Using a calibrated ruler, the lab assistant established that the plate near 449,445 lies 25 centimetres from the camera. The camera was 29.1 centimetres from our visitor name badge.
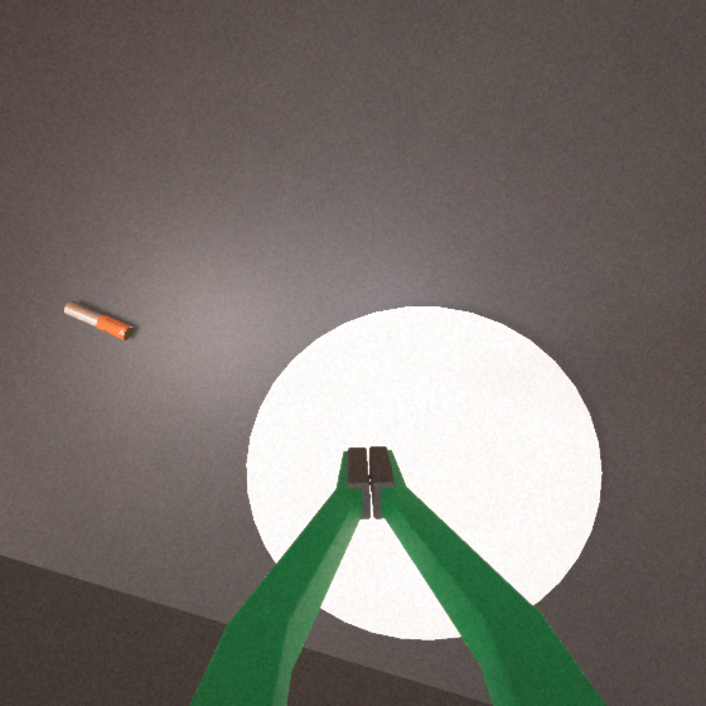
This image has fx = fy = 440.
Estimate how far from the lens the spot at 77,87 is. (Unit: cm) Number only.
23.8
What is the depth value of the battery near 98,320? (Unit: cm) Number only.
24.8
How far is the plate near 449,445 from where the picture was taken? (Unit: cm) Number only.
25
